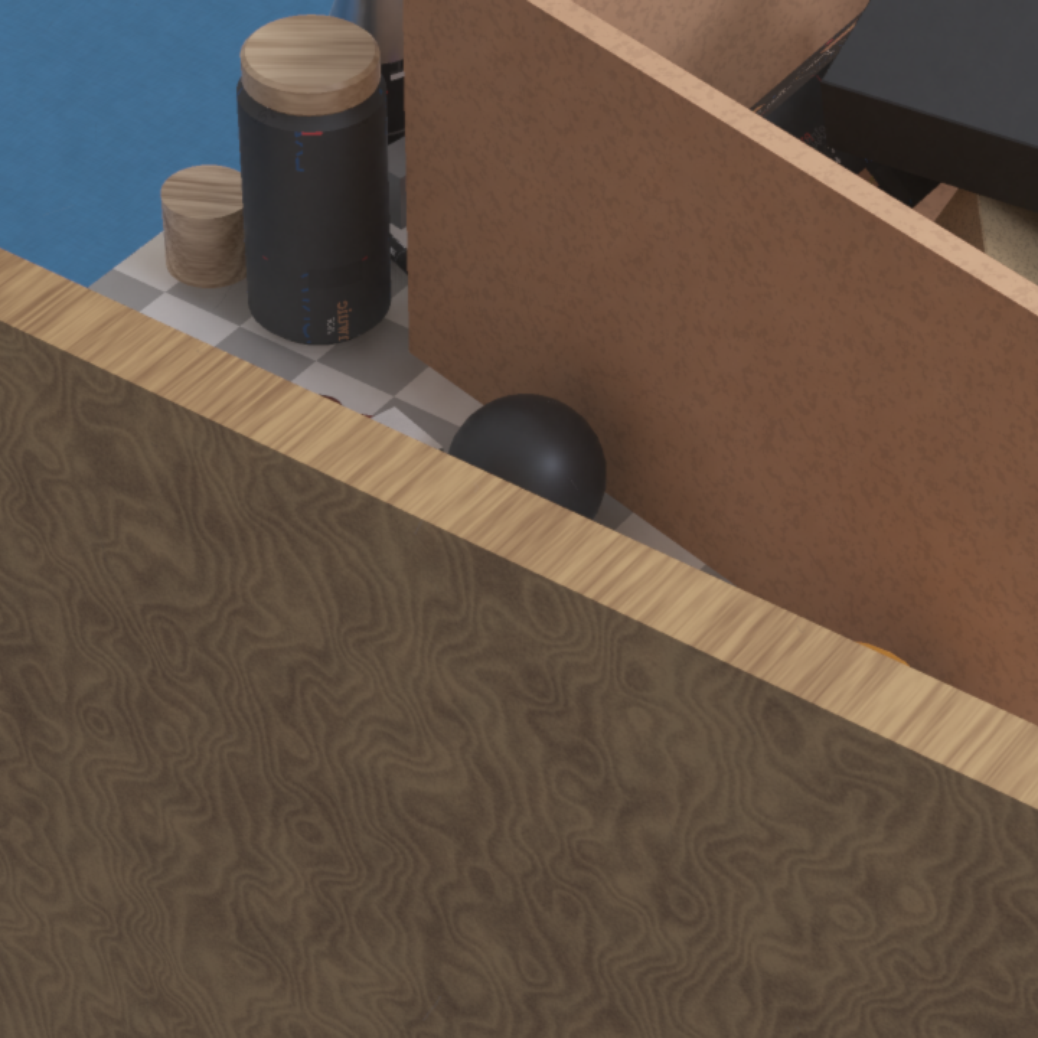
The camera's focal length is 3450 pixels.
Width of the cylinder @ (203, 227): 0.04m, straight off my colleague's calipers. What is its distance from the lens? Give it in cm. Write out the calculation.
Actual size ≈ 4.0 cm (from the question)
Endpoints: (164, 229), (243, 224)
Size in pixels = √((243 - 164)² + (229 - 224)²) = 79 px
Depth = focal length · actual size / size in pixels = 3450 · 4.0 / 79 = 174.7 cm
